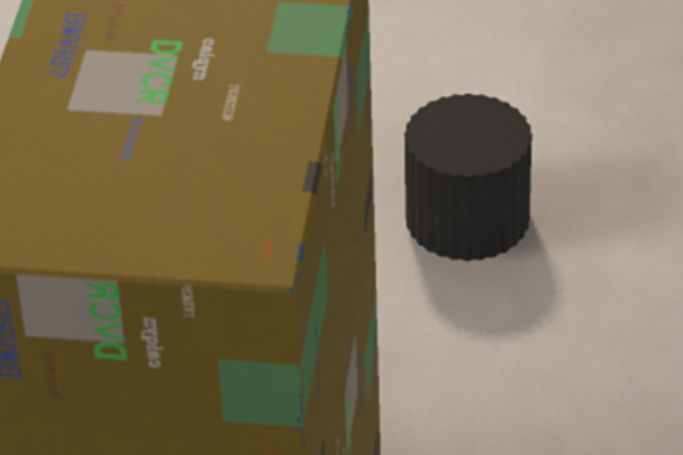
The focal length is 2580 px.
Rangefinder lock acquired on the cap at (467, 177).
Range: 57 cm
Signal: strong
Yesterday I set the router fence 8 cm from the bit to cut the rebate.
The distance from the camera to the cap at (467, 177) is 57 cm.
